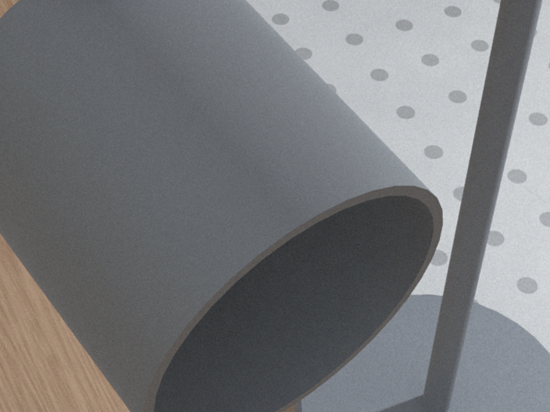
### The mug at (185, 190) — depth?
~26.6 cm.

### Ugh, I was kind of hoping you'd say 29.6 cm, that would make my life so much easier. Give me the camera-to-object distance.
~26.6 cm.

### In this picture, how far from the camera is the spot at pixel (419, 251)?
~31.6 cm.

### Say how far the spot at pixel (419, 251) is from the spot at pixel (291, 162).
~6.1 cm.

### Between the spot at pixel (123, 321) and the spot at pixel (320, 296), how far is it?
~8.1 cm.

